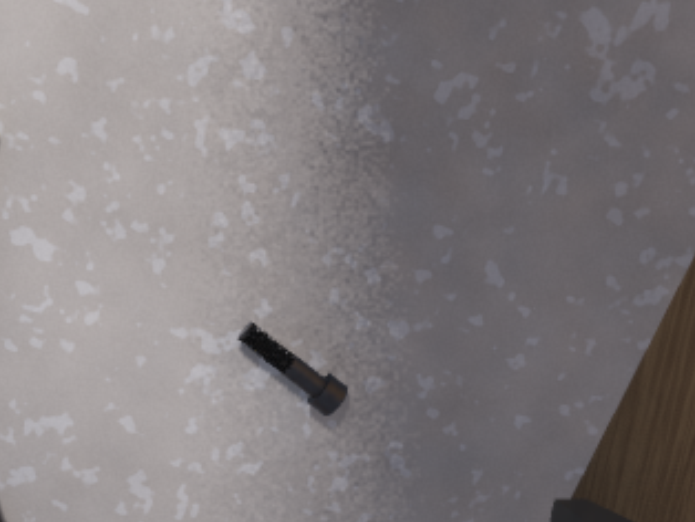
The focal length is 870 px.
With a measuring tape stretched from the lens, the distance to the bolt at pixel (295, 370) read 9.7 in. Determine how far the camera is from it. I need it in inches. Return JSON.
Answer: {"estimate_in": 9.7}
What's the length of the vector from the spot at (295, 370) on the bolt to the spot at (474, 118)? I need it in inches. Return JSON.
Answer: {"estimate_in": 3.4}
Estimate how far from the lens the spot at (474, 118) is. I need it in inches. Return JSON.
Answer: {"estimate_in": 9.6}
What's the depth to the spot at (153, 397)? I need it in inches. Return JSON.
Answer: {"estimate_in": 10}
